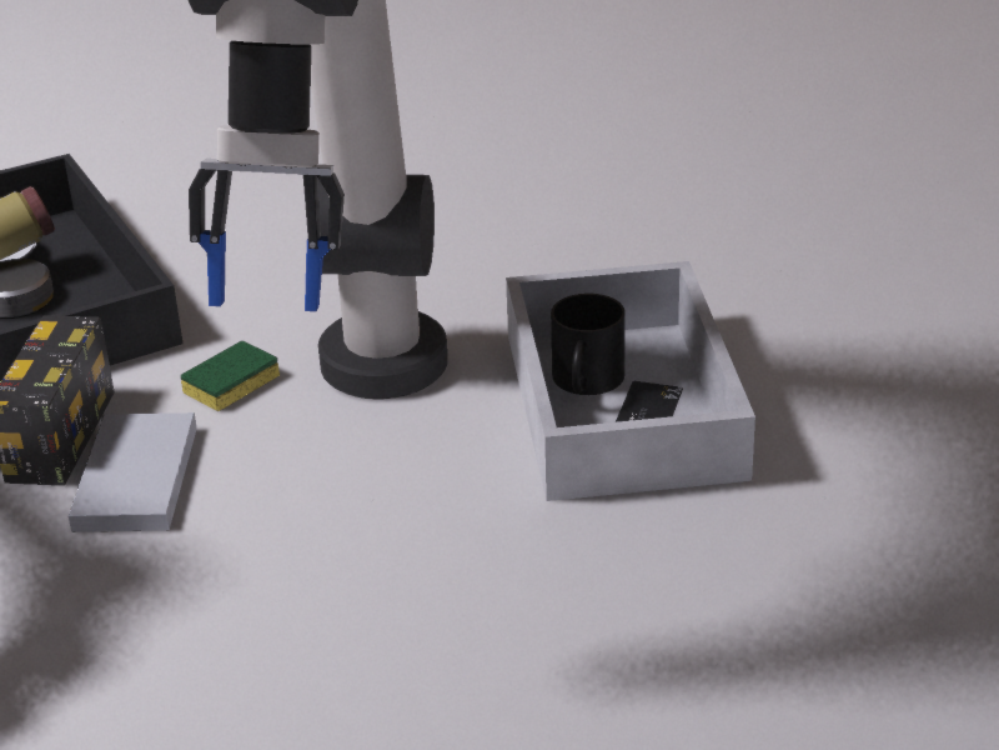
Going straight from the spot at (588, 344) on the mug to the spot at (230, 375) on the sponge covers 0.38 metres.
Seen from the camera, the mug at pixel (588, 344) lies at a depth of 1.79 metres.
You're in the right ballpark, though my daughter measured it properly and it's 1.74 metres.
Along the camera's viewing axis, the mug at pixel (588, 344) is 1.74 metres out.
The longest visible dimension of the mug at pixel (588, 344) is 0.1 metres.
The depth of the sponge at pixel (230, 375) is 1.79 metres.
